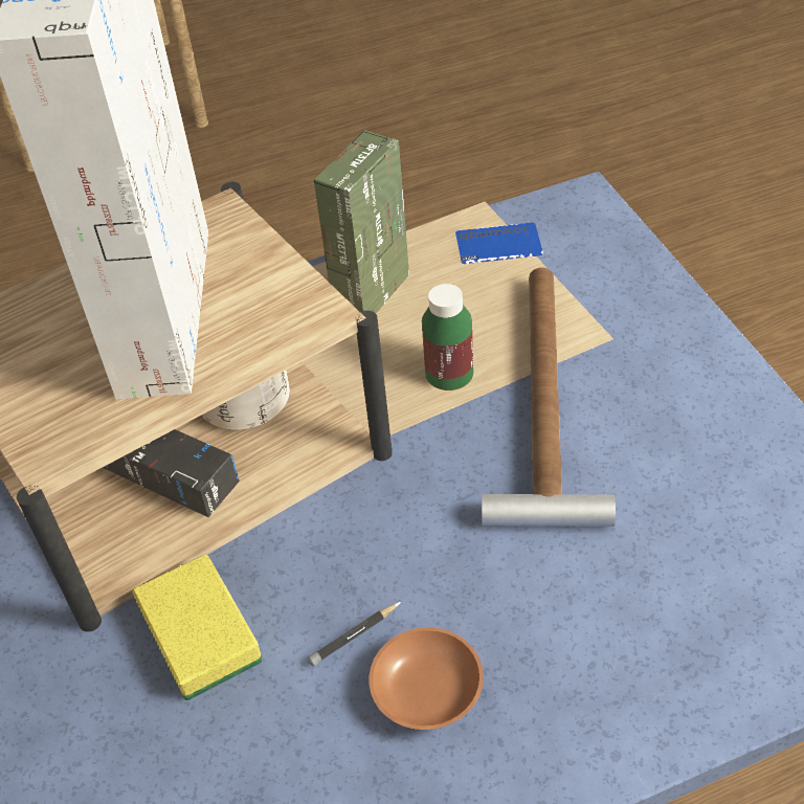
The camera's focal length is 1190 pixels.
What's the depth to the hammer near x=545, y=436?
40.8 inches.

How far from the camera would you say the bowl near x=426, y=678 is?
35.7 inches.

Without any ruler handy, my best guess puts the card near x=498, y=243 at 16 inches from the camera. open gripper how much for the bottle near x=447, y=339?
1.7 inches.

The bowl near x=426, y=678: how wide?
3.3 inches.

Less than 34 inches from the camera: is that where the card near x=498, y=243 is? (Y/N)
N.

